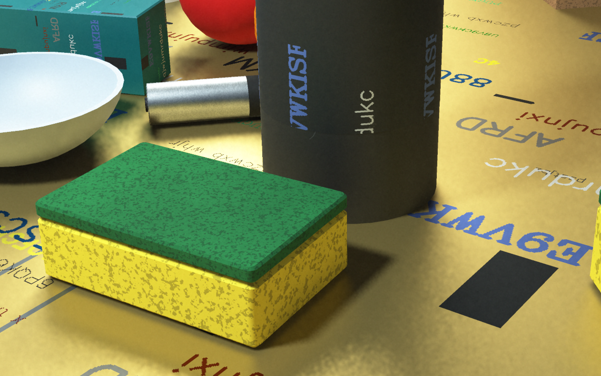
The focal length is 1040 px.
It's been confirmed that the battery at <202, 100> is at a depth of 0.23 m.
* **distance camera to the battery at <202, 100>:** 0.23 m.
